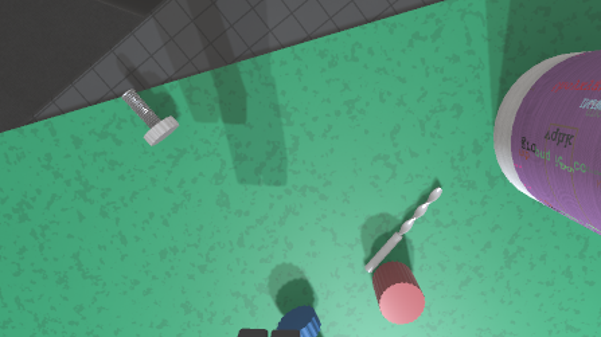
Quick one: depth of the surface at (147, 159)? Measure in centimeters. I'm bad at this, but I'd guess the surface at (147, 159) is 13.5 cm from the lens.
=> 17.1 cm.
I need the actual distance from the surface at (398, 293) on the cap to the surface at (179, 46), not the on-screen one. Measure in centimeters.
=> 14.1 cm.
